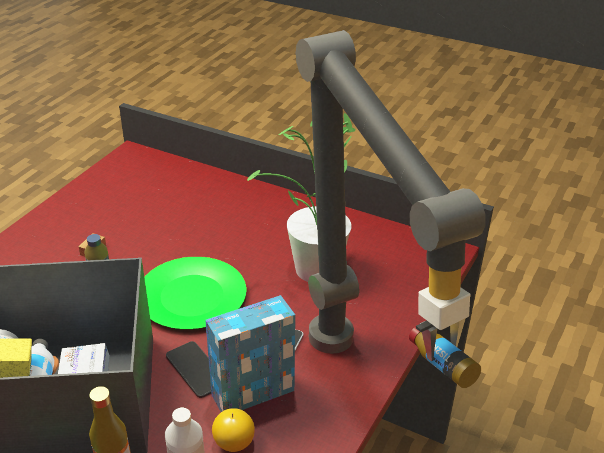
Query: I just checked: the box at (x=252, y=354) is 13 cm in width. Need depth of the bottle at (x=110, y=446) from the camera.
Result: 103 cm
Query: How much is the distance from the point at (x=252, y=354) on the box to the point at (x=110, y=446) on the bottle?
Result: 24 cm
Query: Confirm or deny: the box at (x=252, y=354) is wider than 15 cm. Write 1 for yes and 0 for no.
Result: 0
